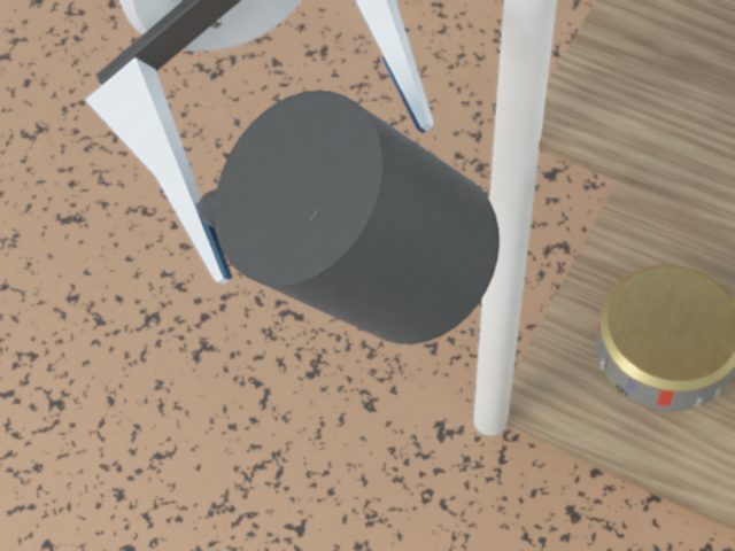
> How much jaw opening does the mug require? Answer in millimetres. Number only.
66
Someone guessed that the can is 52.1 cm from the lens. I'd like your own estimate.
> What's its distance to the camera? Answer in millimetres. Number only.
863
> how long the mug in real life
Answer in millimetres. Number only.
102
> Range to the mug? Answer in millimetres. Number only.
471
